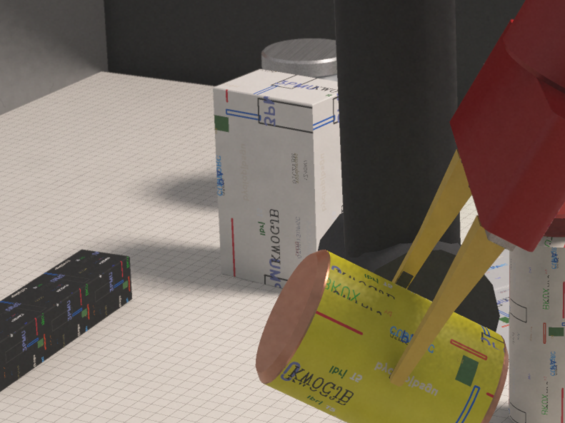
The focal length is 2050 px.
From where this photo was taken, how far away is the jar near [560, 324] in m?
Approximately 1.268 m.
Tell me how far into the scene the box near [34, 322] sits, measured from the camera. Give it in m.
Approximately 1.424 m.
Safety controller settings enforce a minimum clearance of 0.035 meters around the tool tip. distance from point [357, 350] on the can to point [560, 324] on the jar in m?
Approximately 0.3 m.
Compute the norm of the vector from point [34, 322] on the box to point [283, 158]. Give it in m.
Approximately 0.23 m.
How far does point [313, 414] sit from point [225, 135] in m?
Approximately 0.284 m.
